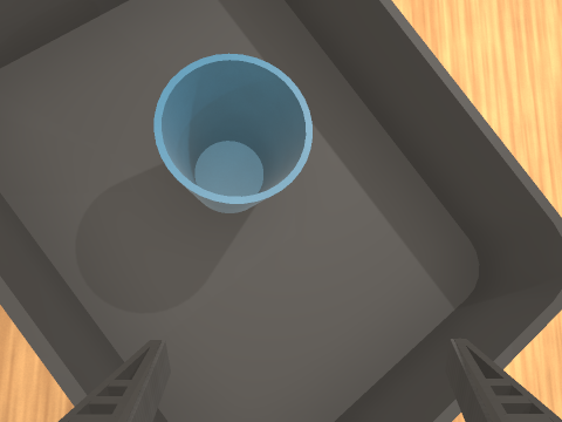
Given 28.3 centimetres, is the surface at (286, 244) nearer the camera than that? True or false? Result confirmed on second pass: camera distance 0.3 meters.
False.
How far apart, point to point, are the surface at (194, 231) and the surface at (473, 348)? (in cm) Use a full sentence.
The vector from the surface at (194, 231) to the surface at (473, 348) has a length of 18.7 centimetres.
